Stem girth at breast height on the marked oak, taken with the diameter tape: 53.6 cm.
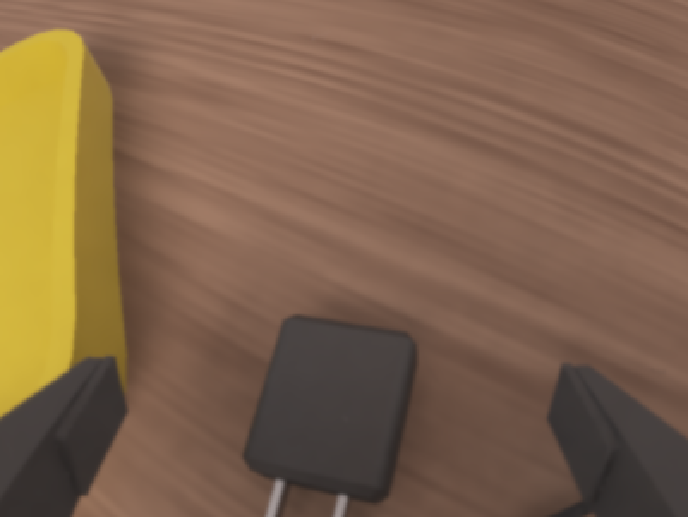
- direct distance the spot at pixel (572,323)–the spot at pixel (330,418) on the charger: 6.1 cm
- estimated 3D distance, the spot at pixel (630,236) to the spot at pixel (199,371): 11.4 cm
